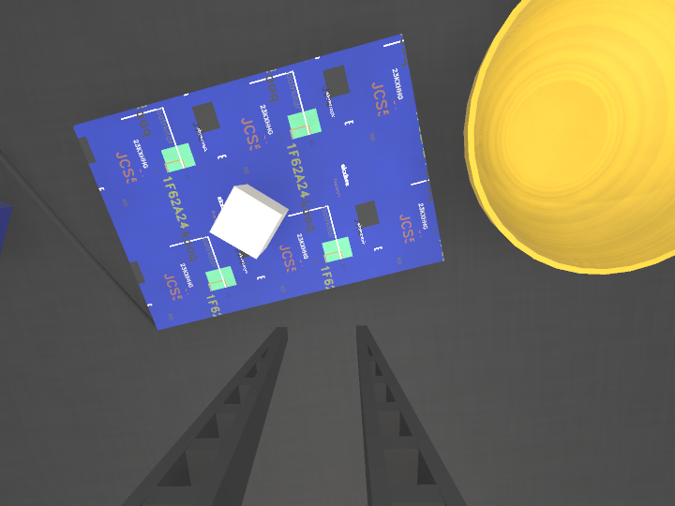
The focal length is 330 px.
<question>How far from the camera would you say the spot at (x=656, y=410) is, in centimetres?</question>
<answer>26.3</answer>
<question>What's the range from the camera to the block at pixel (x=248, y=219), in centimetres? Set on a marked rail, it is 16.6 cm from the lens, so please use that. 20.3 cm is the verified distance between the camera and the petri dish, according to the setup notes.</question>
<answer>16.6</answer>
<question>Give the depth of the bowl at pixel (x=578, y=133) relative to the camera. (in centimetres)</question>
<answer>19.8</answer>
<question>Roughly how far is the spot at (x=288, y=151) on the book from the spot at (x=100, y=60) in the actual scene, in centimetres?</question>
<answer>12.1</answer>
